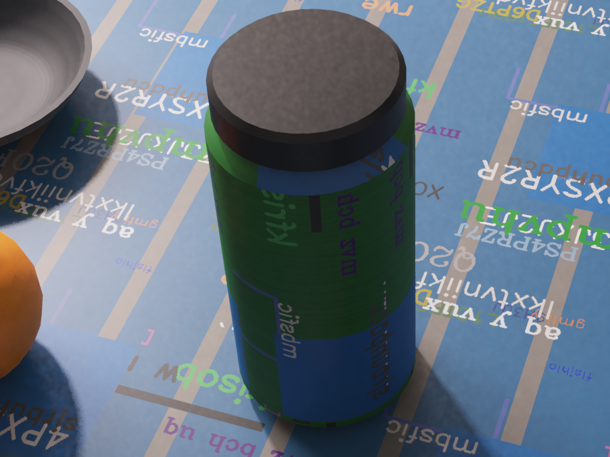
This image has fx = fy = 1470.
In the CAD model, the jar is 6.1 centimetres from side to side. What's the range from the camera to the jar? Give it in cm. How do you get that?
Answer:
Physical span ≈ 6.1 cm (as stated)
Edges: (217, 218), (415, 217)
Apparent span = √((415 - 217)² + (218 - 217)²) = 198 px
Depth = focal length × physical span / apparent span = 1470 × 6.1 / 198 = 45.3 cm
